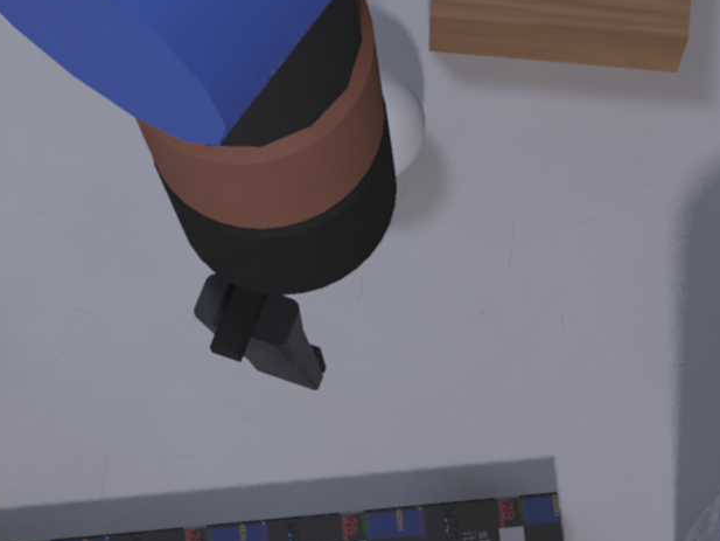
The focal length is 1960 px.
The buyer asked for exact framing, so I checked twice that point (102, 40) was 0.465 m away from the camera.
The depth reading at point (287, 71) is 0.517 m.
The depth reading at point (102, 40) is 0.465 m.
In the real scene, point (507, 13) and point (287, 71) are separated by 0.44 m, point to point.
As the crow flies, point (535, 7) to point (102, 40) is 0.505 m.
